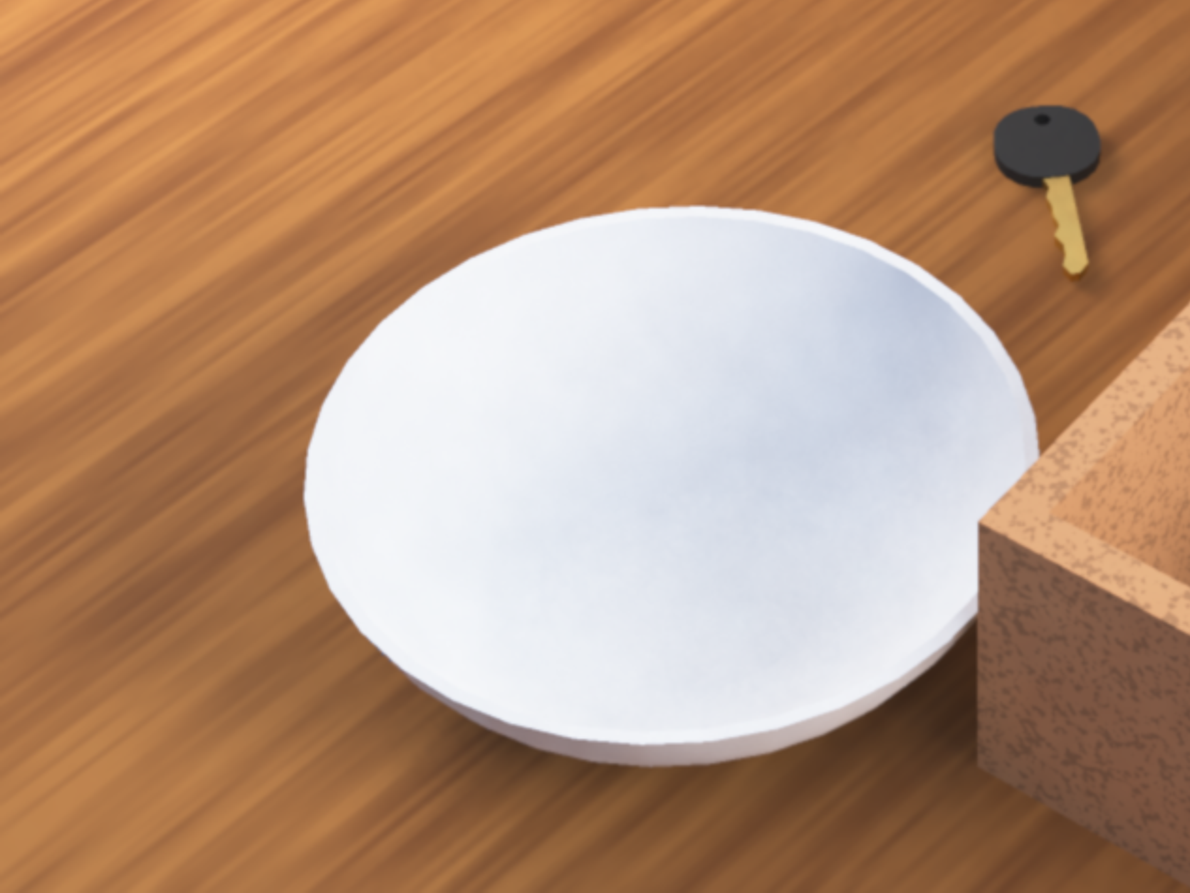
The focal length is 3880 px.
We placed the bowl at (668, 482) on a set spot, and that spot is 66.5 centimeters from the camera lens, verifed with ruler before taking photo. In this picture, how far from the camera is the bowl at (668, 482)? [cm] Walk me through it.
Distance from the camera = 66.5 cm (from the question)
So the depth is 66.5 cm.
